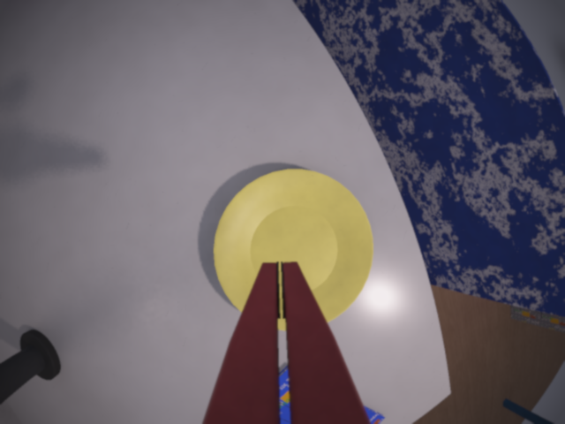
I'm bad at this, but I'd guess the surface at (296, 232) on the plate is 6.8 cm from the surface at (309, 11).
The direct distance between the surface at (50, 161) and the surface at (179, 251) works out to 26.2 cm.
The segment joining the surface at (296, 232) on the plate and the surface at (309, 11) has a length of 97.5 cm.
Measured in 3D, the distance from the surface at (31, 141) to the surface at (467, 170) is 93 cm.
